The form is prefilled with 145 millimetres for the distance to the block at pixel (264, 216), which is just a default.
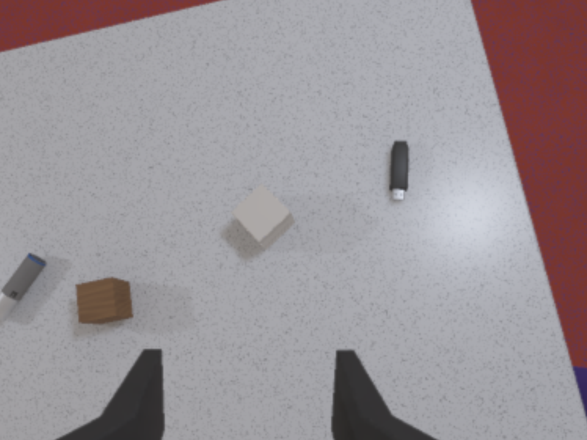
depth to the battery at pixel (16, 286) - 325 millimetres
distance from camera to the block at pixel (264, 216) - 302 millimetres
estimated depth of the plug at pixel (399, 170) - 321 millimetres
